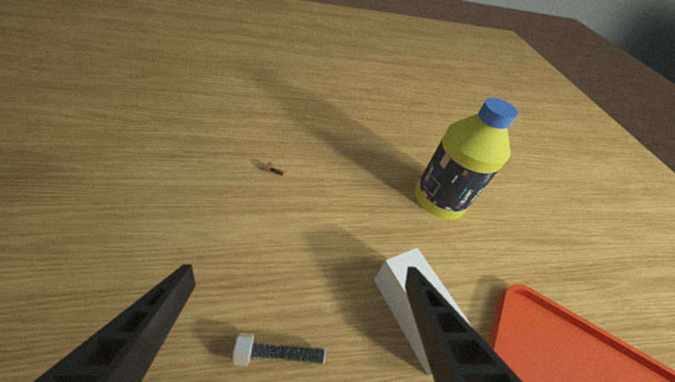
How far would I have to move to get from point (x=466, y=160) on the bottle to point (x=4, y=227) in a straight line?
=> 0.411m
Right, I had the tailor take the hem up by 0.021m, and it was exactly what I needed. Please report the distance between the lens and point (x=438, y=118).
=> 0.487m
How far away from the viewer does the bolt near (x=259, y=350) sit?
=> 0.219m
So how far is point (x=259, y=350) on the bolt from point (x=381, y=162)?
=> 0.258m
